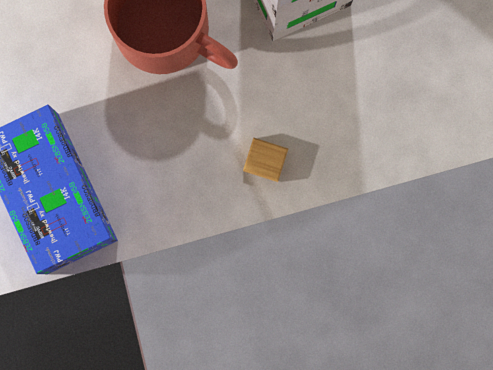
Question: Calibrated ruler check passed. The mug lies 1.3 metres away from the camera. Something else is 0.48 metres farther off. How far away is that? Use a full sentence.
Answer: That would be 1.78 metres.

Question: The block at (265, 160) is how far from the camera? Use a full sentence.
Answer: Relative to the camera, the block at (265, 160) sits at a depth of 1.27 metres.

